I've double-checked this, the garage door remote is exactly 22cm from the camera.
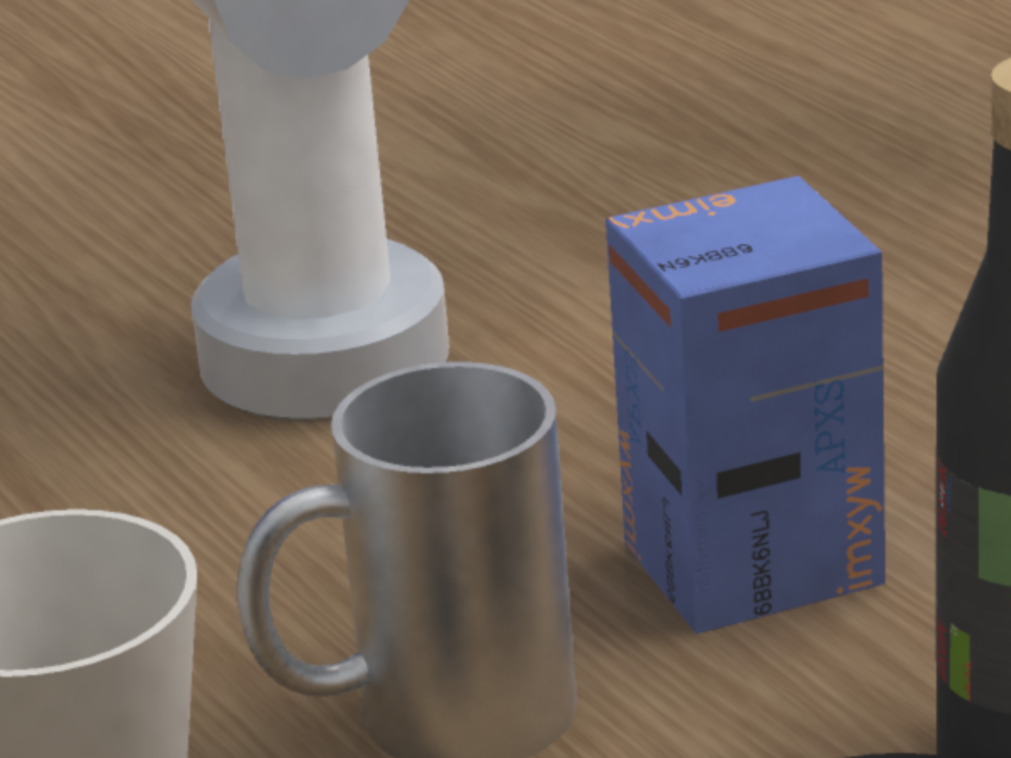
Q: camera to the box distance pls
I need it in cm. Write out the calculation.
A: Real span ≈ 14.1 cm
Opposite edges: (740, 188), (766, 615)
Span in the image = √((766 − 740)² + (615 − 188)²) = 428 px
Focal length ≈ 3180 px
Depth = focal length × real span / span in the image = 3180 × 14.1 / 428 = 104.8 cm
